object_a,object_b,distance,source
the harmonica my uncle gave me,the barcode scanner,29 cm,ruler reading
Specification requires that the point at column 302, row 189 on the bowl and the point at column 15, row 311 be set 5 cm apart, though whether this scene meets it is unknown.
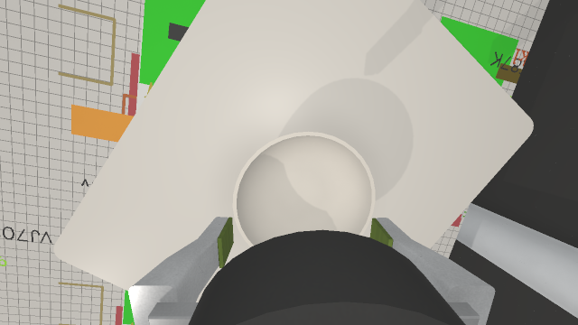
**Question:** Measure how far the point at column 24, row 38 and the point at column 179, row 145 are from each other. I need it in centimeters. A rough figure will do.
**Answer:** 13

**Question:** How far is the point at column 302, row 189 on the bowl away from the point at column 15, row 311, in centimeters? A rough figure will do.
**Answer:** 30

